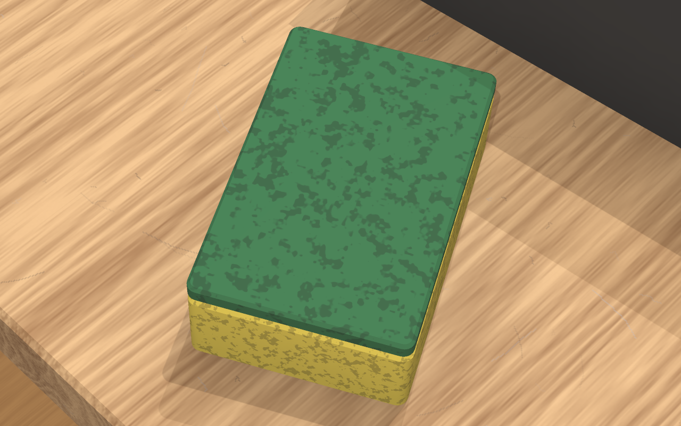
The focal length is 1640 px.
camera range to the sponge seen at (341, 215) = 464 millimeters
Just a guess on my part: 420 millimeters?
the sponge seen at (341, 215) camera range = 464 millimeters
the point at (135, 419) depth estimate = 465 millimeters
